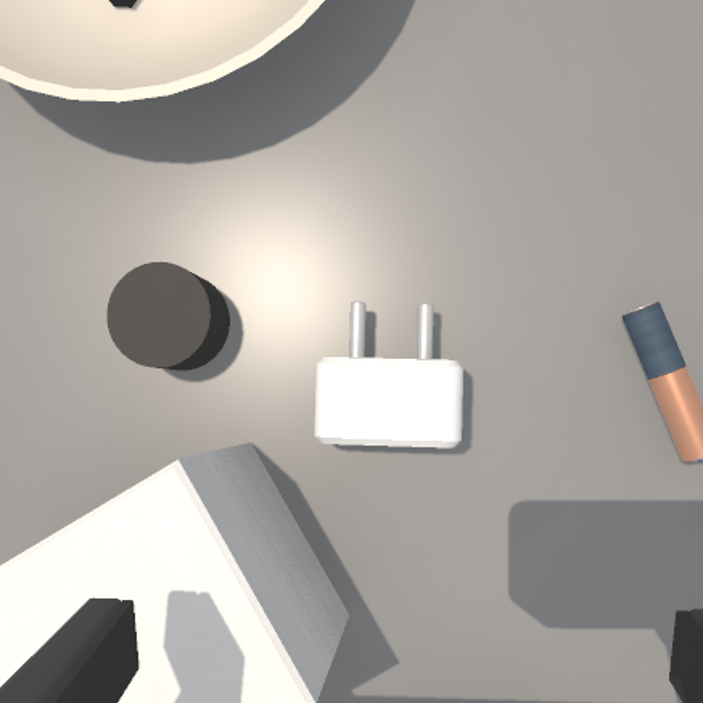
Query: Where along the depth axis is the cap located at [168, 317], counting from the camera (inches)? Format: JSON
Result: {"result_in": 7.1}
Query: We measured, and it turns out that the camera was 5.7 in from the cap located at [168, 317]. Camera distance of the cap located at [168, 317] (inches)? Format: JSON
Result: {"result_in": 5.7}
